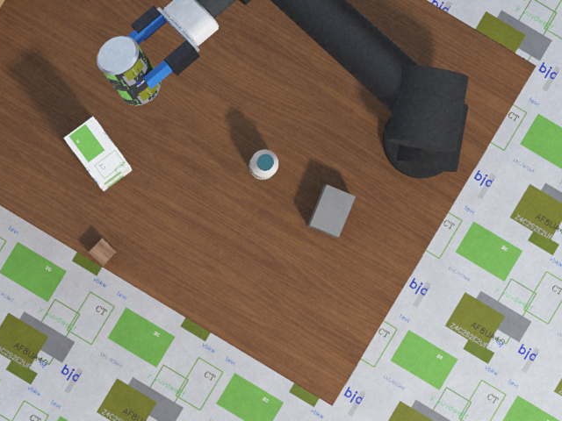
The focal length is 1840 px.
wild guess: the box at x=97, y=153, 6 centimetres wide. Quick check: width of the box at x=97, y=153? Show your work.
Distance from the camera ≈ 321.9 cm
Edge pixels: (83, 164), (112, 142)
Size in the image = √((112 − 83)² + (164 − 142)²) = 36 px
Physical size = distance from the camera × size in the image ÷ focal length = 321.9 × 36 ÷ 1840 = 6.3 cm
